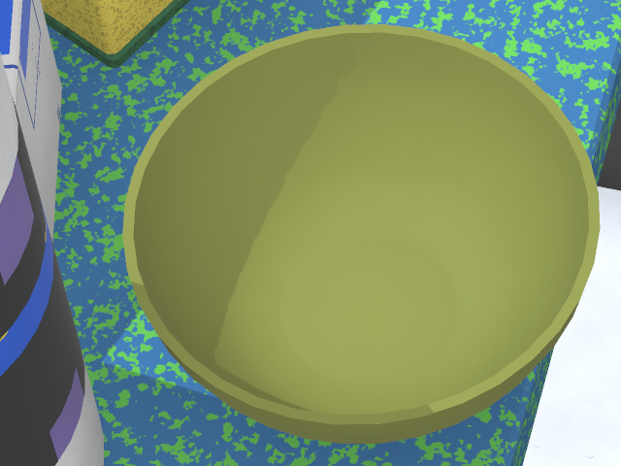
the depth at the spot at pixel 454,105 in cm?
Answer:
78.6
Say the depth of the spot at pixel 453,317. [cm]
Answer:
78
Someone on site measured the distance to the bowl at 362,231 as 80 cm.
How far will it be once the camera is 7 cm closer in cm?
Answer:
73
